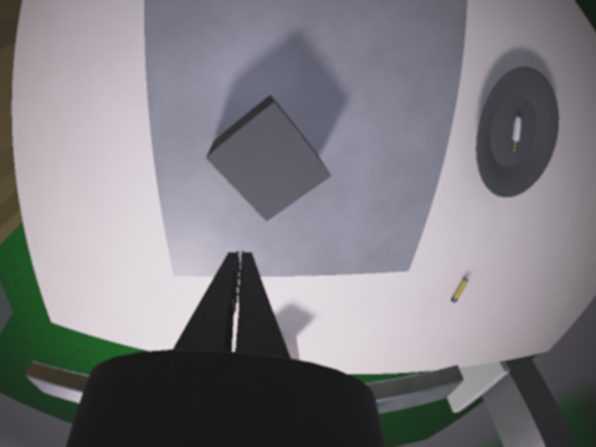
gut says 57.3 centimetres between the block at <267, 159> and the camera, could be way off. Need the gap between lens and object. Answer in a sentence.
Seen from the camera, the block at <267, 159> lies at a depth of 20.7 centimetres.
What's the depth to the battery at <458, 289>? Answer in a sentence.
The range from the camera to the battery at <458, 289> is 38.5 centimetres.
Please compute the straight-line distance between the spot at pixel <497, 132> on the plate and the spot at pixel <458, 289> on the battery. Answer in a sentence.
The distance from the spot at pixel <497, 132> on the plate to the spot at pixel <458, 289> on the battery is 23.2 centimetres.
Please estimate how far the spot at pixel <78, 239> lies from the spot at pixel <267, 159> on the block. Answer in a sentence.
The direct distance between the spot at pixel <267, 159> on the block and the spot at pixel <78, 239> works out to 24.2 centimetres.
